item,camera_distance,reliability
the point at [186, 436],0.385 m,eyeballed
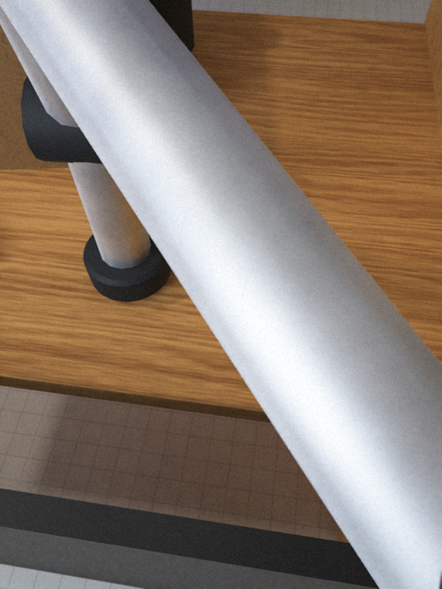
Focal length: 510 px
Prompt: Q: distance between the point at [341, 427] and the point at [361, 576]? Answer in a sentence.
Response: A straight line from the point at [341, 427] to the point at [361, 576] would be 0.201 m long.

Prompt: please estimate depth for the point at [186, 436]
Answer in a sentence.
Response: The depth of the point at [186, 436] is 1.096 m.

